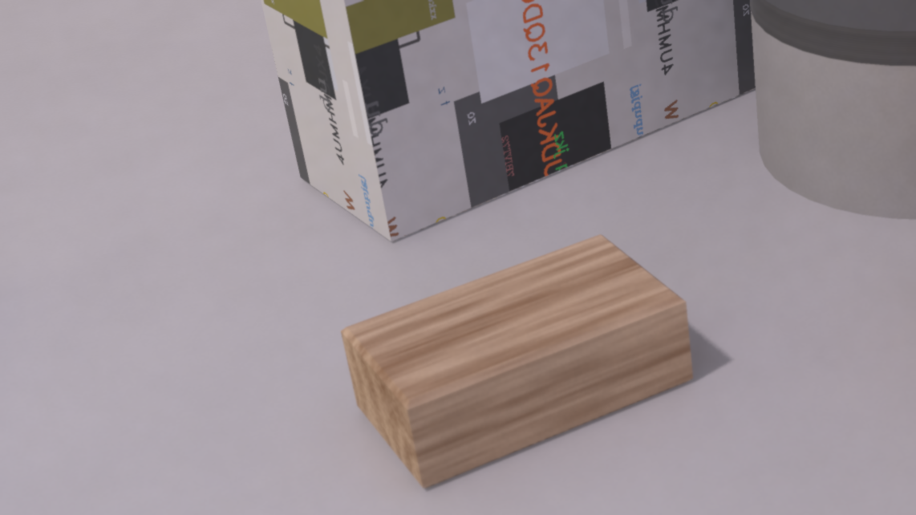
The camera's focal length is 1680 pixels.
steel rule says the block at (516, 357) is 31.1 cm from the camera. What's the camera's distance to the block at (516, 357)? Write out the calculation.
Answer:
Distance = 31.1 cm (as stated)
There's nothing to calculate: the depth is 31.1 cm.
